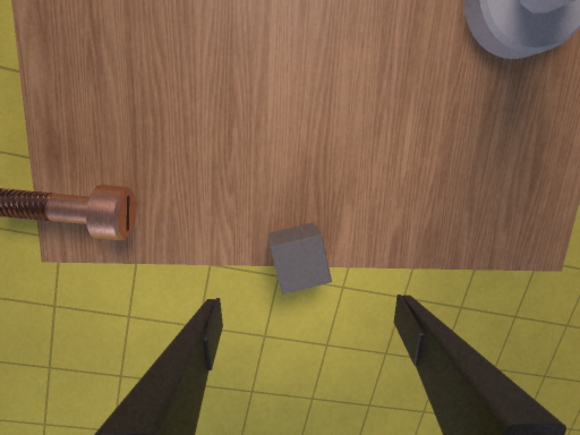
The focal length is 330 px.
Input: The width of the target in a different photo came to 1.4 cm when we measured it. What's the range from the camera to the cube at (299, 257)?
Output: Around 23 cm
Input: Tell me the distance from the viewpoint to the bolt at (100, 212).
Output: Around 21 cm
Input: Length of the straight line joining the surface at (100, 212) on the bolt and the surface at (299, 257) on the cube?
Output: Around 13.5 cm
